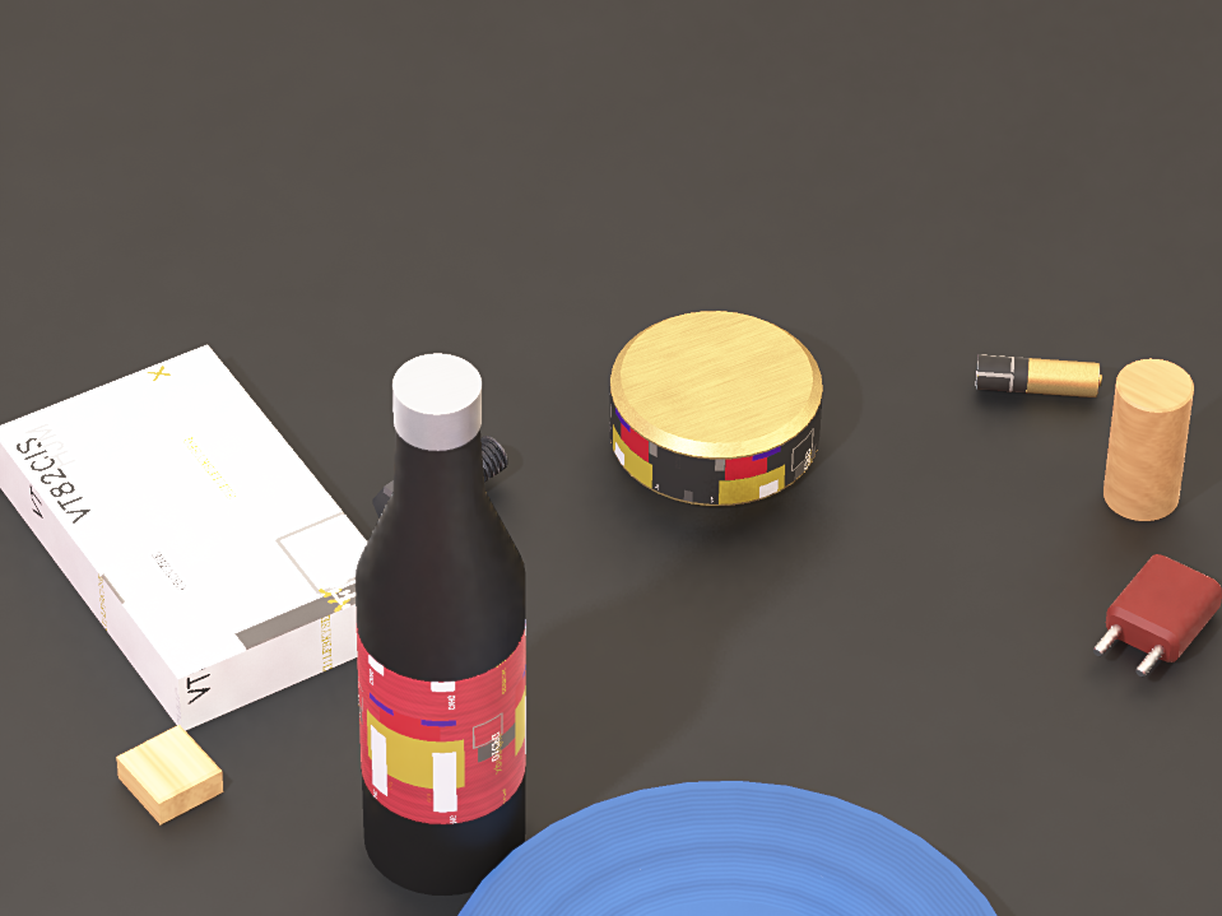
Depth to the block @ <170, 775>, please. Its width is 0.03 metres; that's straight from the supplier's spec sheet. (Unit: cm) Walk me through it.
Real span = 3.0 cm (your figure)
Opposite edges: (134, 793), (206, 755)
Span in pixels = sqrt((206 - 134)^2 + (793 - 755)^2) = 81 px
Focal length ≈ 4810 px
Distance = focal length * real span / span in pixels = 4810 * 3.0 / 81 = 178.1 cm
